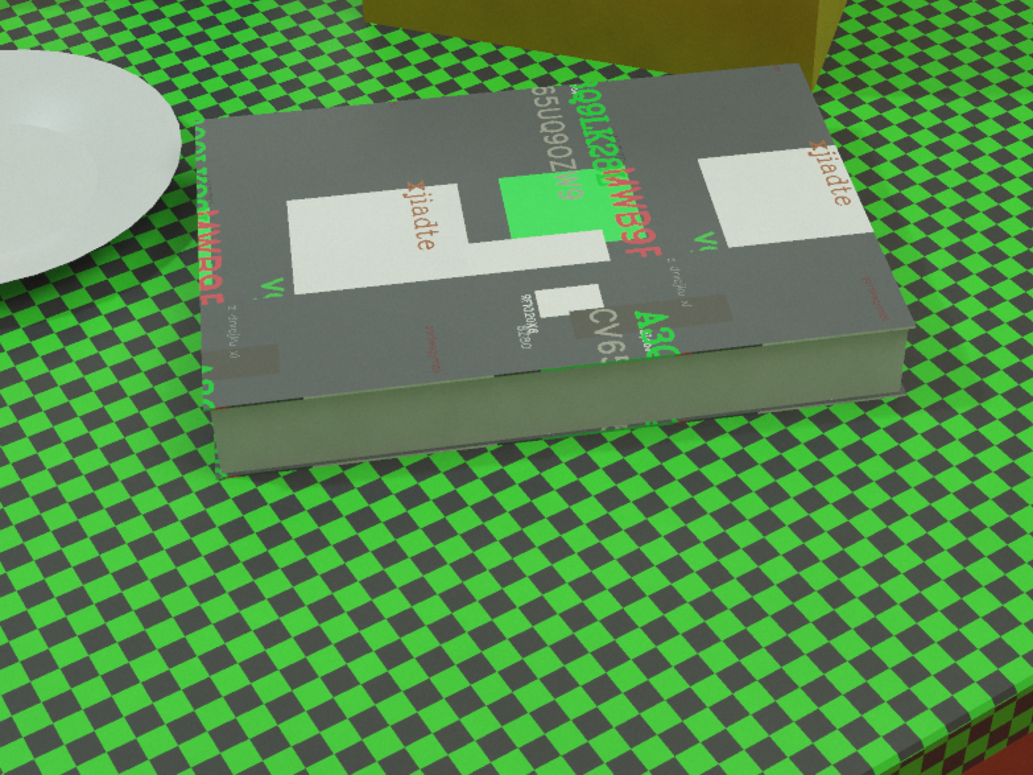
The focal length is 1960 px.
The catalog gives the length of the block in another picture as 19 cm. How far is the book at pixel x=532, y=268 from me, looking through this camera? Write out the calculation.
Real size ≈ 23.6 cm
Edge pixels: (201, 300), (867, 219)
Apparent size = √((867 - 201)² + (300 - 219)²) = 671 px
Depth = focal length × real size / apparent size = 1960 × 23.6 / 671 = 68.9 cm
